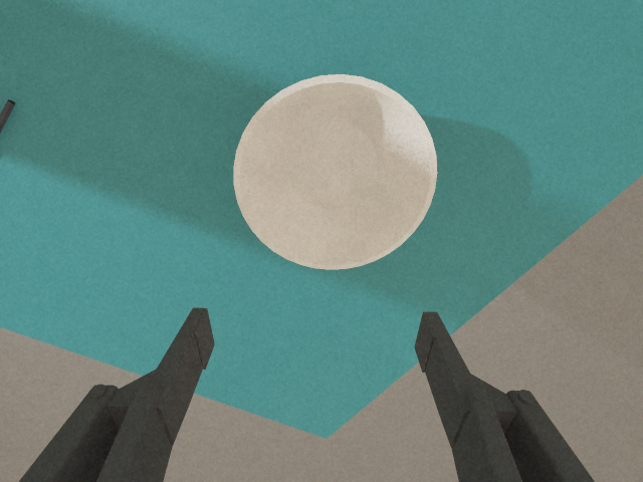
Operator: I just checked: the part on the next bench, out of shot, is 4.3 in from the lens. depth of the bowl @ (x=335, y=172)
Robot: 7.2 in
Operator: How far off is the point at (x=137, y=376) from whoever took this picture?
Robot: 66.7 in
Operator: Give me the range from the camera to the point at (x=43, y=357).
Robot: 63.4 in
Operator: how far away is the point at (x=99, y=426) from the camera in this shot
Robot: 3.8 in
